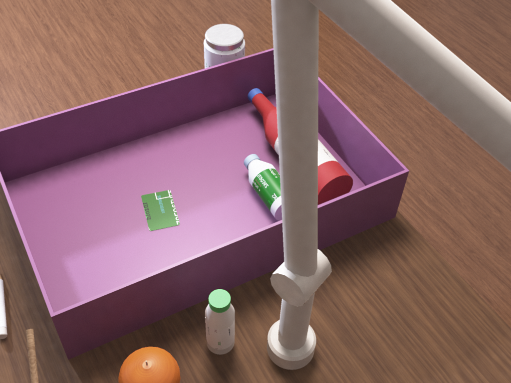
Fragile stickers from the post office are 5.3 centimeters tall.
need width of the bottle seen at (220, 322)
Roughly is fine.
4 centimeters

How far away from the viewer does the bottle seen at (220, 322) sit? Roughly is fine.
88 centimeters

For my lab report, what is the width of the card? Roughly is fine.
5 centimeters

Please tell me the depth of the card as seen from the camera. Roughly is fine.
112 centimeters

